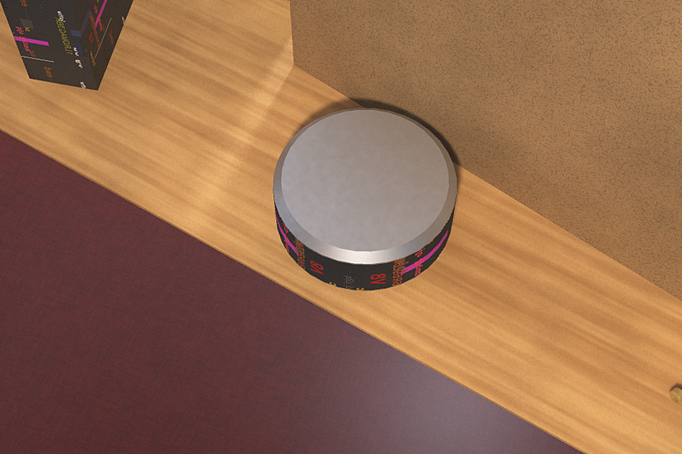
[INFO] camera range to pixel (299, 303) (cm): 158.8
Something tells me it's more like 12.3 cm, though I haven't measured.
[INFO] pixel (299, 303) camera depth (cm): 158.8
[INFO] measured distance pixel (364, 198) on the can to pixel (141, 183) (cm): 11.9
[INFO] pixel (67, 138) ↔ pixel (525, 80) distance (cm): 23.6
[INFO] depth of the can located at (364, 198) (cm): 54.1
